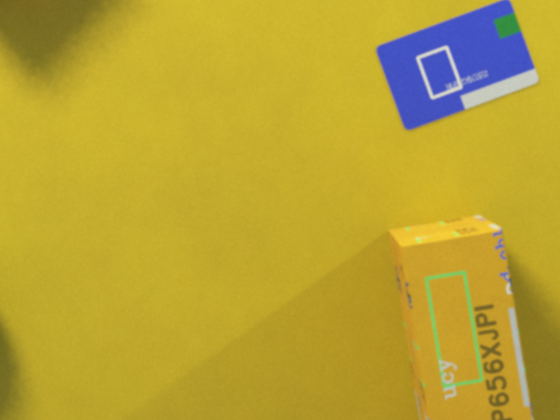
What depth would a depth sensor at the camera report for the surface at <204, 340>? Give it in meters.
2.06
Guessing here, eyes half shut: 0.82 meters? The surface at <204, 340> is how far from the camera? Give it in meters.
2.06
